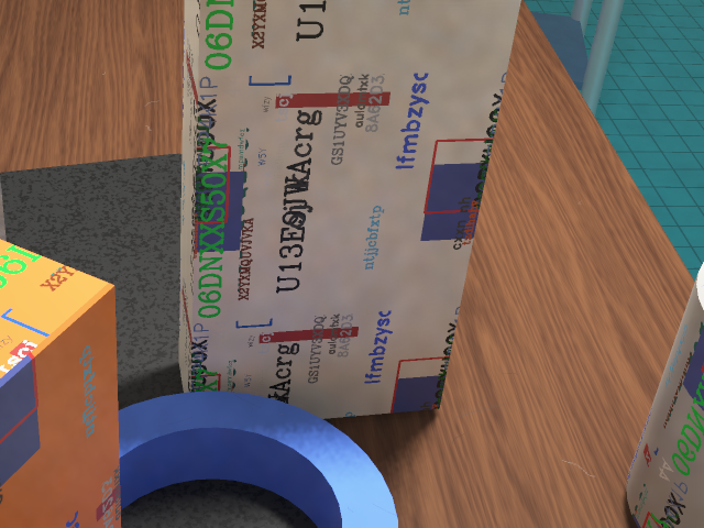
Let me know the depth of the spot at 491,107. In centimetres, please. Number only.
35.1
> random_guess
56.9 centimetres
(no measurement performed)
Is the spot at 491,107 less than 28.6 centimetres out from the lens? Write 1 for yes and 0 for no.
0
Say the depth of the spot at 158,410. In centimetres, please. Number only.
37.8
